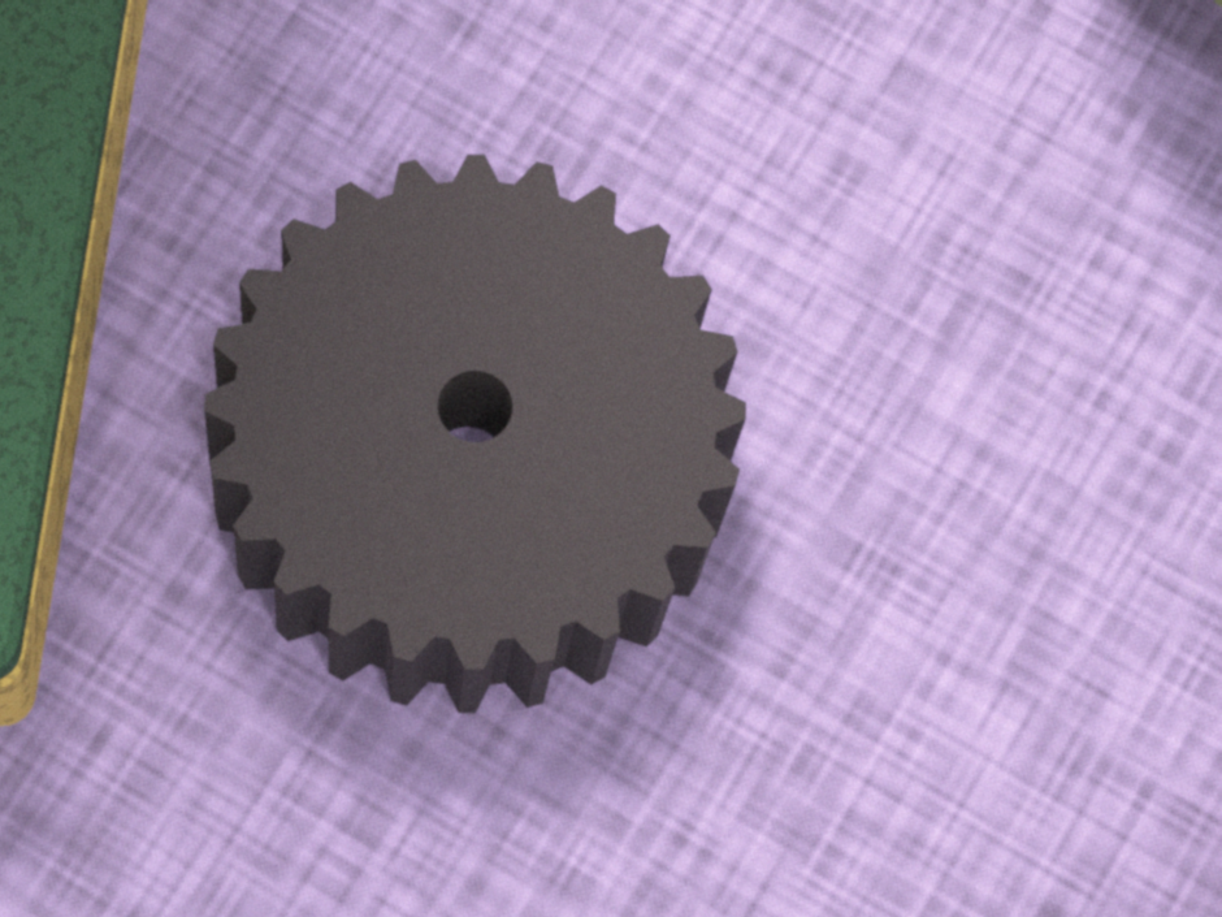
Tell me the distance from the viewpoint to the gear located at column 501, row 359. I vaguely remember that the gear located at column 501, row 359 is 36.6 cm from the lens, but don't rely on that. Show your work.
Physical size ~ 5.3 cm
Endpoints: (209, 464), (743, 402)
Size in the image = sqrt((743 - 209)**2 + (464 - 402)**2) = 538 px
Focal length ~ 3730 px
Distance from the camera = focal length * physical size / size in the image = 3730 * 5.3 / 538 = 36.7 cm
